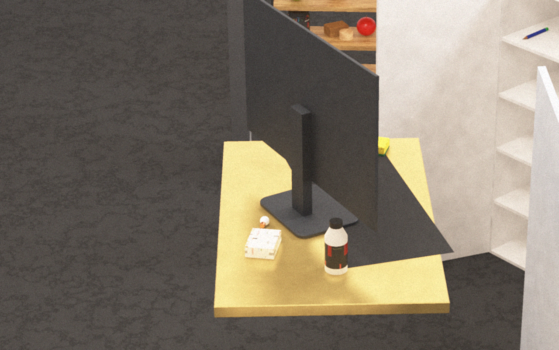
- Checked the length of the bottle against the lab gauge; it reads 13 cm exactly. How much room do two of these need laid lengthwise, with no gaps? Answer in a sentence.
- That would be 26 cm.
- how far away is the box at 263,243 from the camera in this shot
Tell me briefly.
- 350 cm from the camera.
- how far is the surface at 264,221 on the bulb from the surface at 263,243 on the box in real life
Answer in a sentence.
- It comes to 12 cm.
